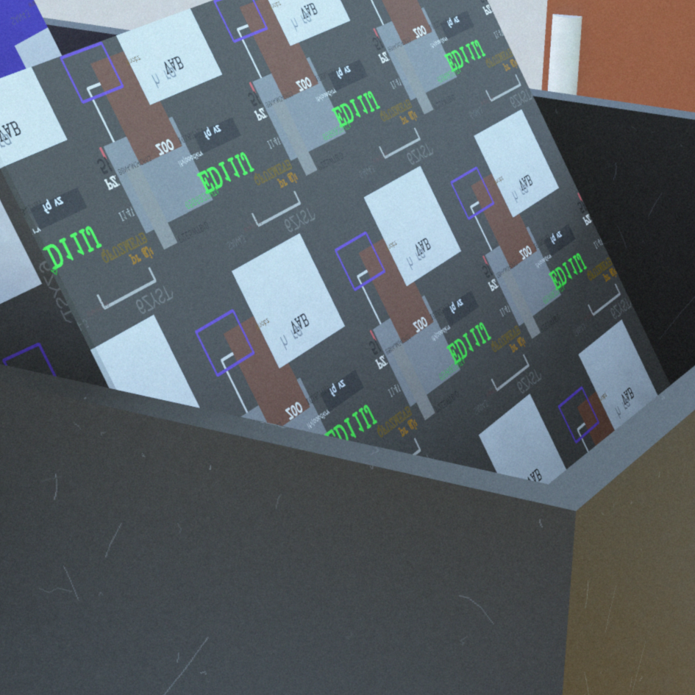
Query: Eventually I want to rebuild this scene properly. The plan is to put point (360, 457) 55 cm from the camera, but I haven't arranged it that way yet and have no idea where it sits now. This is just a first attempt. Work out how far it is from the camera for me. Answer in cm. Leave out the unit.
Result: 43.5
